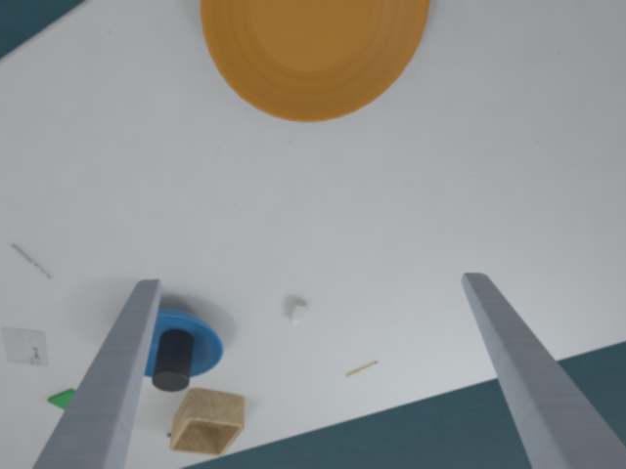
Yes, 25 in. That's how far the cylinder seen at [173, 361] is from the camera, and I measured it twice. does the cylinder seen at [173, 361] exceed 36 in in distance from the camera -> Nope
